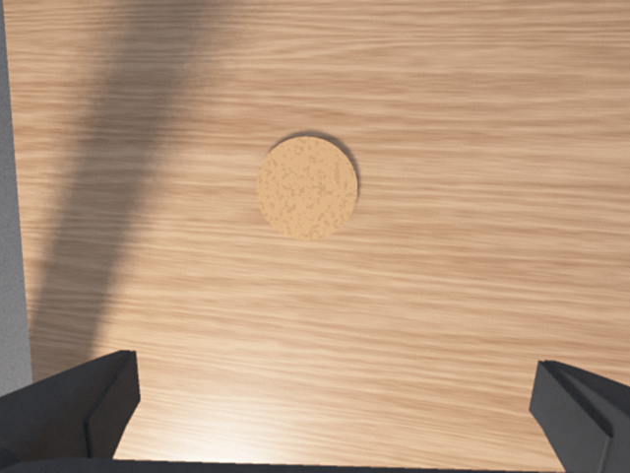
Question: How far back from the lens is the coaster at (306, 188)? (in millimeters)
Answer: Approximately 382 mm.

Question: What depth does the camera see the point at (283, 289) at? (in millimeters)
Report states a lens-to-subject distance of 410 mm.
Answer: 410 mm.

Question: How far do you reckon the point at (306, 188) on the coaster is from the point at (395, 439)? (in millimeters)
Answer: Approximately 246 mm.

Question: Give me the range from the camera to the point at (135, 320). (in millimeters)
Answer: Approximately 442 mm.

